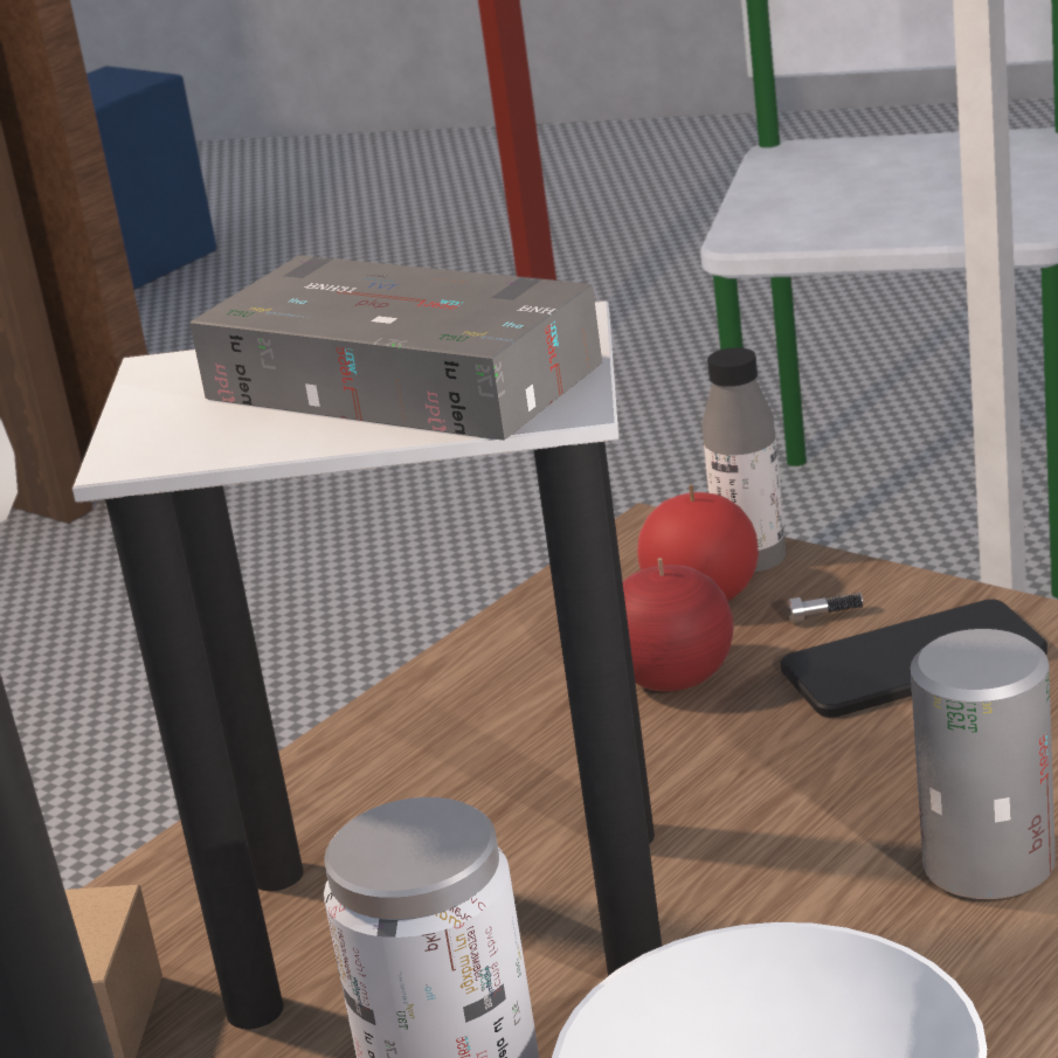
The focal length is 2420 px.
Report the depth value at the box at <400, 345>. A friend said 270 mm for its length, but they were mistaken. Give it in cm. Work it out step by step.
Real span ~ 18.4 cm
Edge pixels: (190, 327), (596, 366)
Span in the image = sqrt((596 - 190)**2 + (366 - 327)**2) = 408 px
Distance = focal length * real span / span in the image = 2420 * 18.4 / 408 = 109.1 cm
